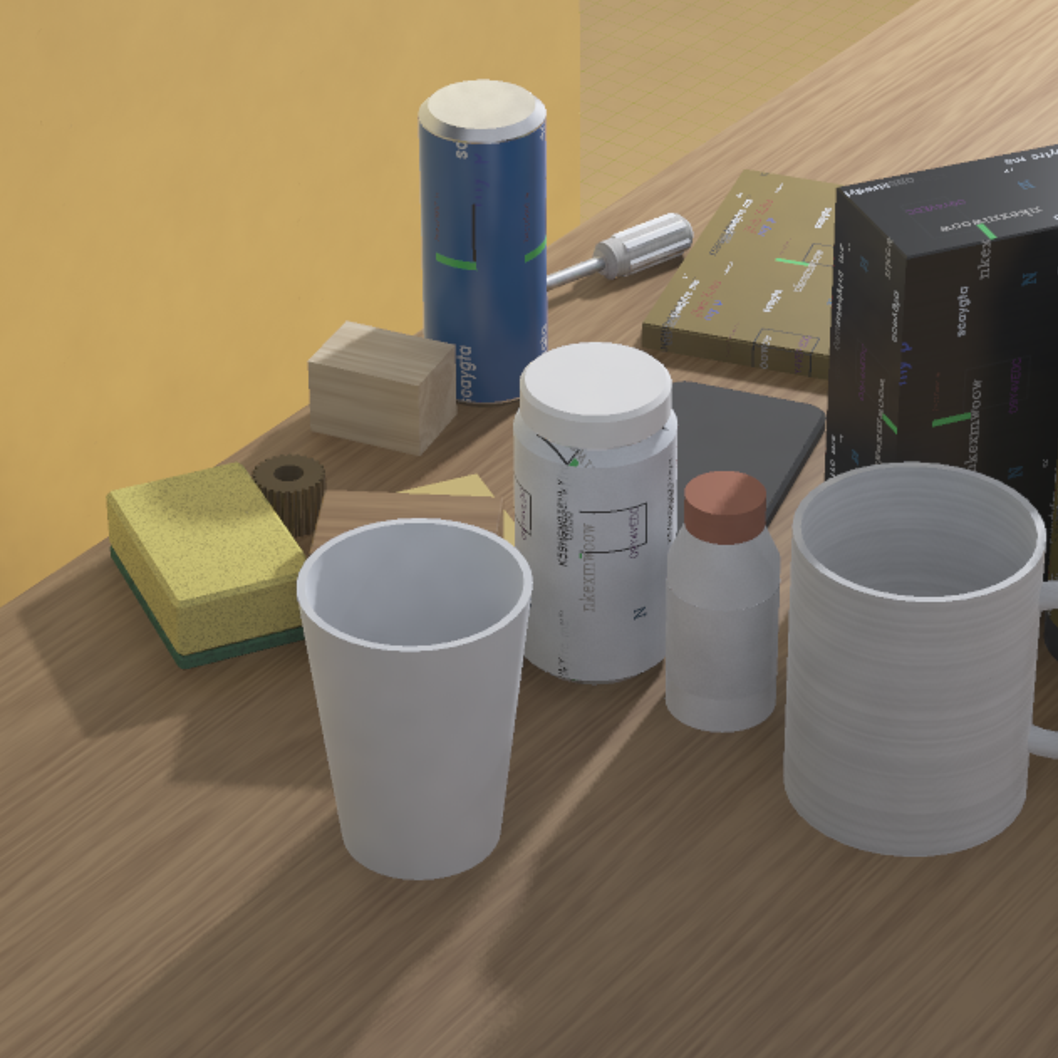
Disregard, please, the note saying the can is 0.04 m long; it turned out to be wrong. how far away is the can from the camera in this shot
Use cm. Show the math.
Real span ≈ 14.0 cm
Edges: (482, 81), (482, 406)
Span in pixels = 406 - 81 = 325 px
Focal length ≈ 3680 px
Depth = focal length · real span / span in pixels = 3680 · 14.0 / 325 = 158.5 cm
